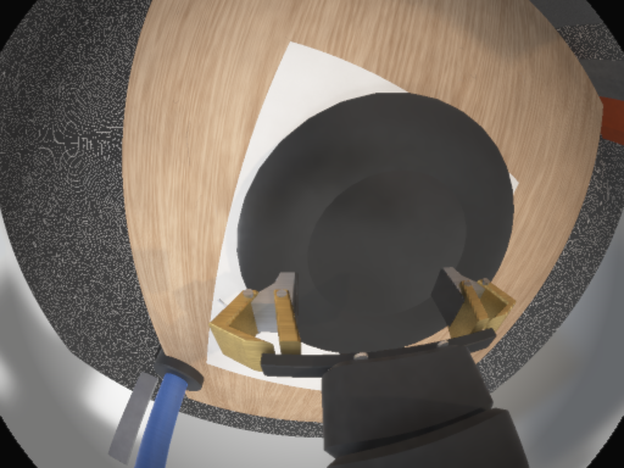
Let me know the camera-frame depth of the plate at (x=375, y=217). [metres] 0.158
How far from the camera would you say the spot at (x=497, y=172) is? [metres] 0.129
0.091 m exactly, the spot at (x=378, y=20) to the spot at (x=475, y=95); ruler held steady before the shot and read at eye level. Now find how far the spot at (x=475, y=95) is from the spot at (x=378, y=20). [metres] 0.091
